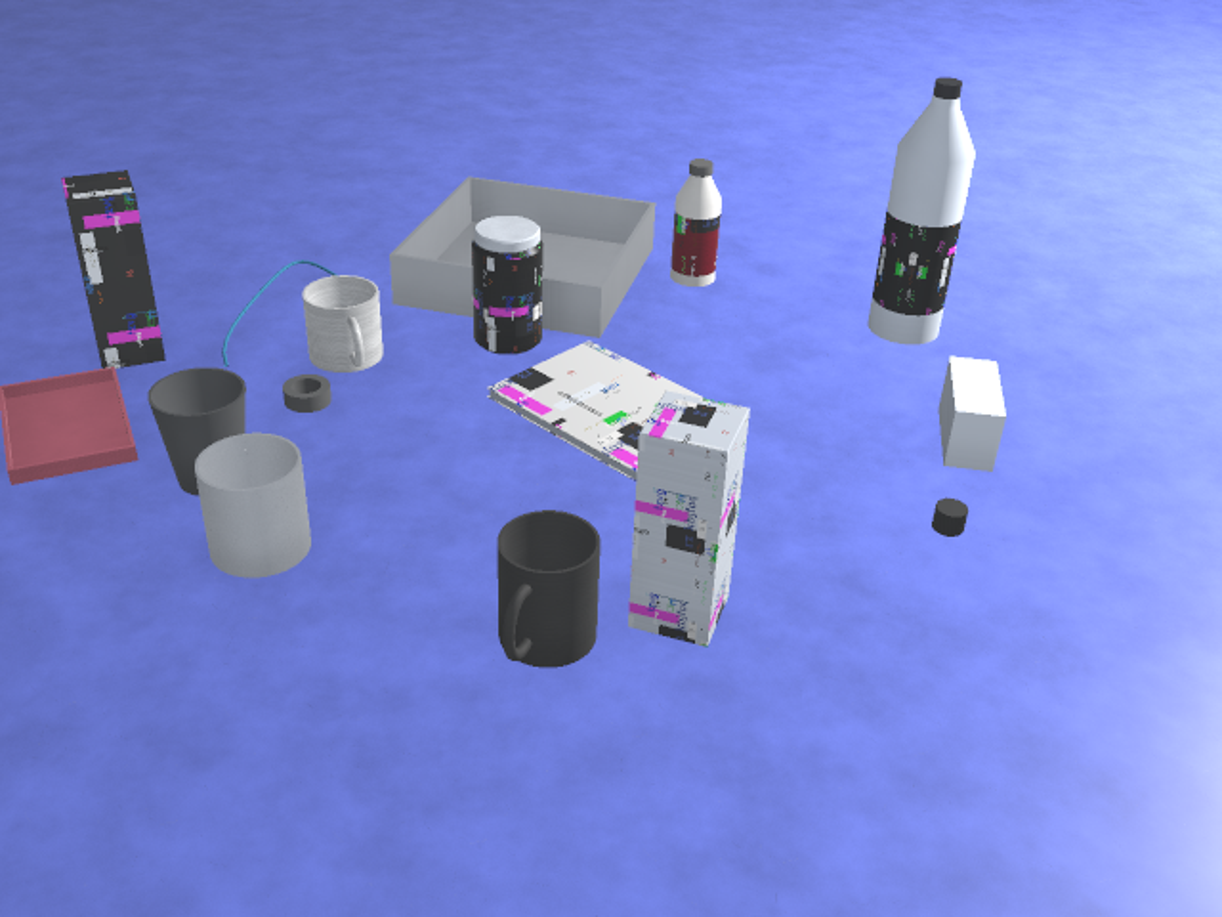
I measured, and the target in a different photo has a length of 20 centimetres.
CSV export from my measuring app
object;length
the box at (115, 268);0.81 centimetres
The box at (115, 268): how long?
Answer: It looks closer to 21.1 centimetres, so I'd double-check that 0.81 centimetres.
